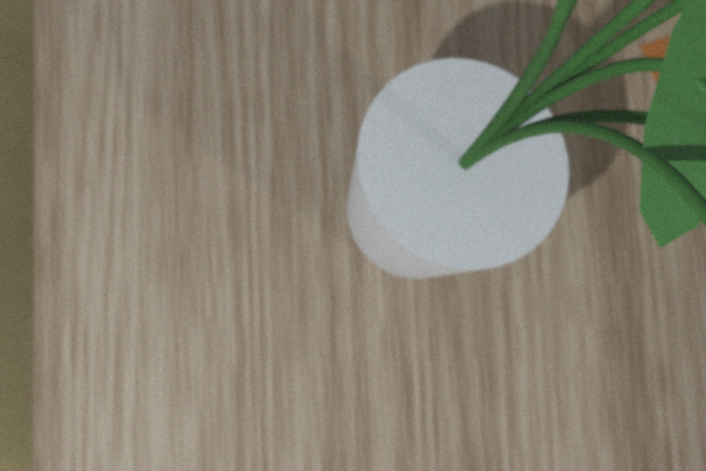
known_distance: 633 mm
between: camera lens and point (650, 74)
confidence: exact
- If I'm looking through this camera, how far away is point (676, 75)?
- The depth is 372 mm.
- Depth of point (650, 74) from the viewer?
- 633 mm from the camera.
